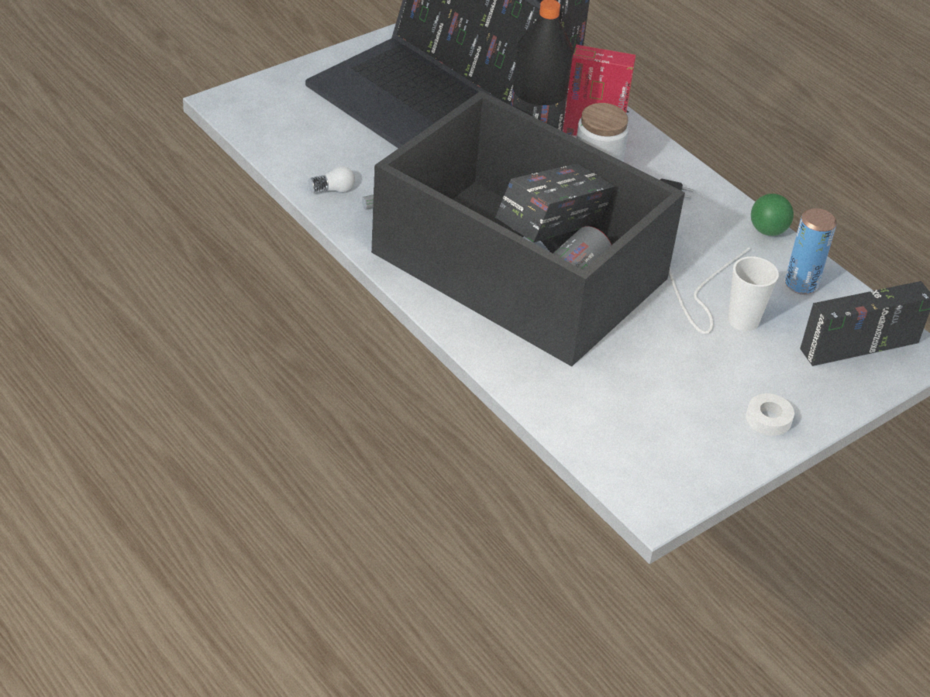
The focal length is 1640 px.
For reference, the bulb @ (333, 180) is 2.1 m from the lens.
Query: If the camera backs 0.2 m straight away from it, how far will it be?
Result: 2.3 m
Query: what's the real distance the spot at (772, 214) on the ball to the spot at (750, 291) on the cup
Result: 0.2 m
